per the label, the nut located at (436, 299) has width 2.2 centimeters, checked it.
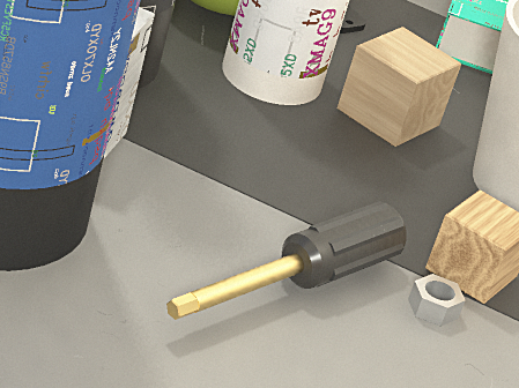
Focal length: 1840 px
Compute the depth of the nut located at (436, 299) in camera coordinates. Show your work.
Real size = 2.2 cm (given)
Edge pixels: (411, 290), (460, 309)
Size in the image = sqrt((460 - 411)^2 + (309 - 290)^2) = 53 px
Depth = focal length * real size / size in the image = 1840 * 2.2 / 53 = 76.4 cm
